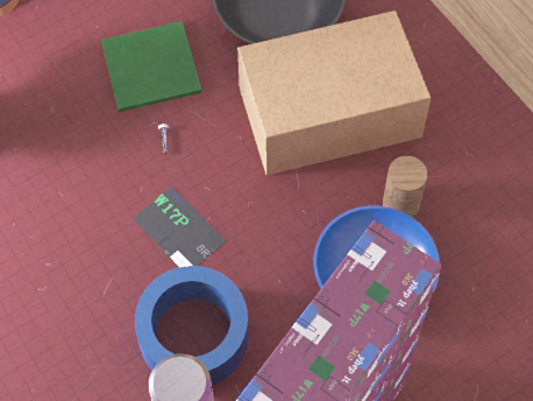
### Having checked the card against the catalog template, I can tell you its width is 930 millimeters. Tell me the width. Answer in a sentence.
That 930 millimeters doesn't fit this picture. I'd estimate 52 millimeters.

